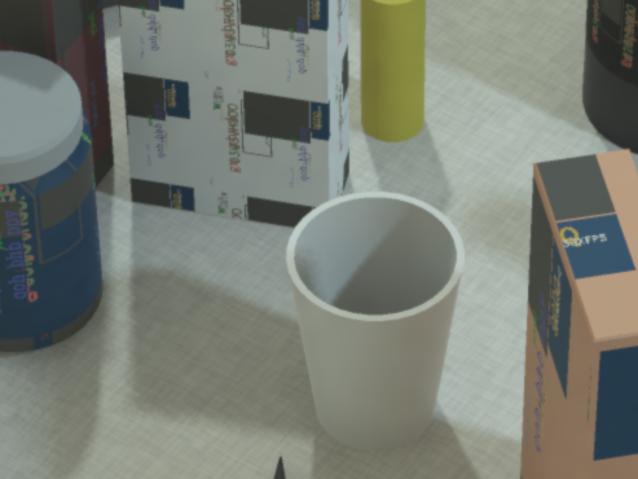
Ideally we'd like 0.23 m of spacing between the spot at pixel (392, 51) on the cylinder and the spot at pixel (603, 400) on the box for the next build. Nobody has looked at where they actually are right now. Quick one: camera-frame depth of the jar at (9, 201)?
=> 1.45 m
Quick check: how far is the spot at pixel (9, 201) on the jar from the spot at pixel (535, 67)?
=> 0.29 m
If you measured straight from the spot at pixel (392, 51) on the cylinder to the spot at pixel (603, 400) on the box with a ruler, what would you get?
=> 0.3 m
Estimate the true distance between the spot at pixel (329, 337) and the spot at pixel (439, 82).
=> 0.23 m
